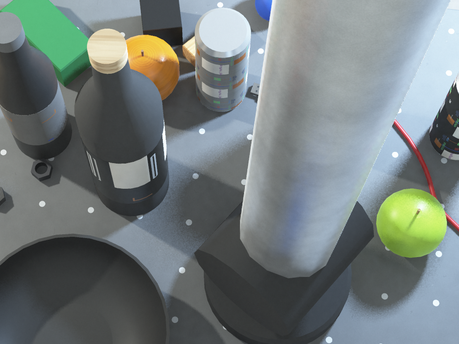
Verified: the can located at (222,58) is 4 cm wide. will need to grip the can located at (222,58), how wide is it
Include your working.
Physical span = 4.0 cm (your figure)
There's nothing to calculate: the width is 4.0 cm.
